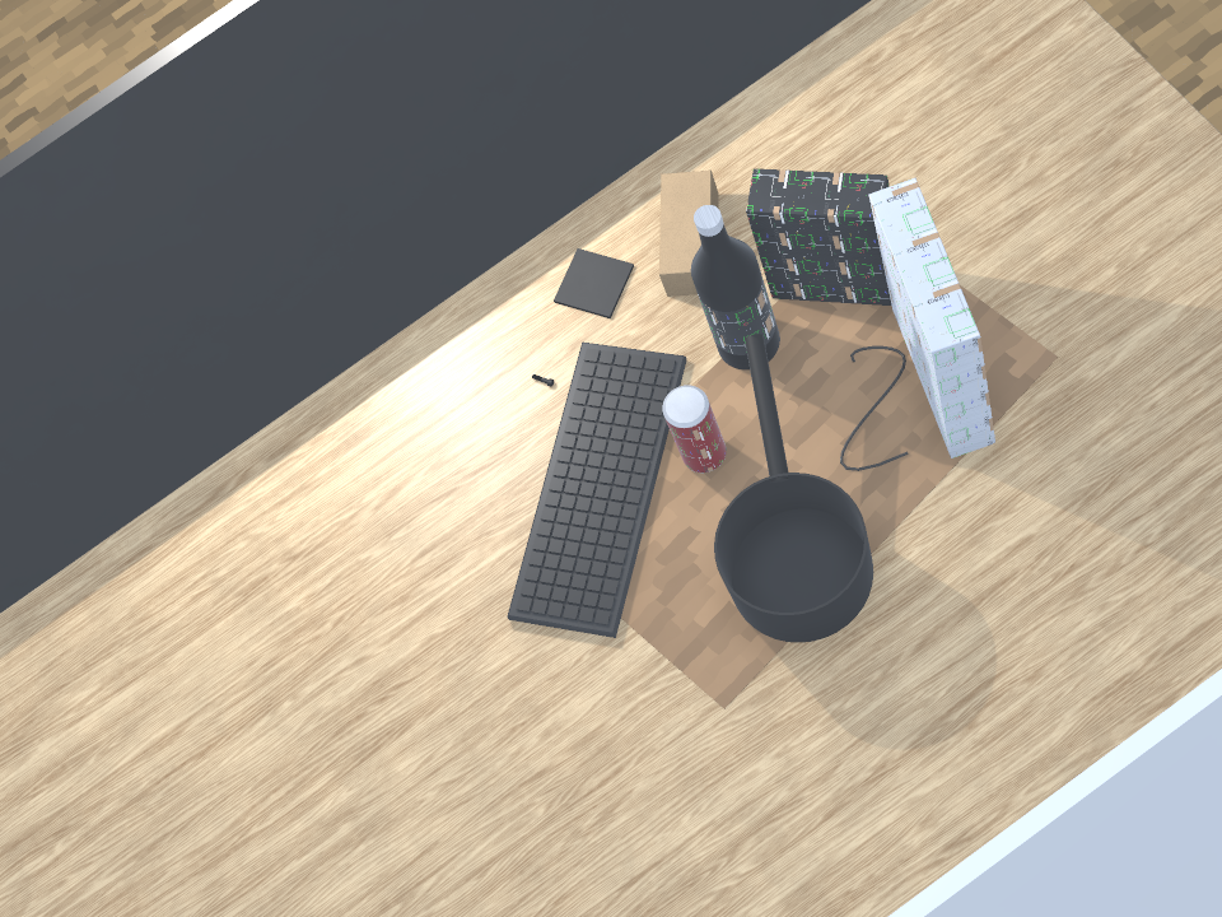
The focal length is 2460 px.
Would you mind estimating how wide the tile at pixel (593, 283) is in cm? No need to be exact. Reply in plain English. I'd put it at 7 cm.
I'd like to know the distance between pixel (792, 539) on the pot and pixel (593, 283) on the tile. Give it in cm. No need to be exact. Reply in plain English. It comes to 43 cm.
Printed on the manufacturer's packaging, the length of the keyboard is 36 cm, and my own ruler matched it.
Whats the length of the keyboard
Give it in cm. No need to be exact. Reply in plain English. 36 cm.
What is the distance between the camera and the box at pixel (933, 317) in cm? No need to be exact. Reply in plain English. The camera is 261 cm from the box at pixel (933, 317).
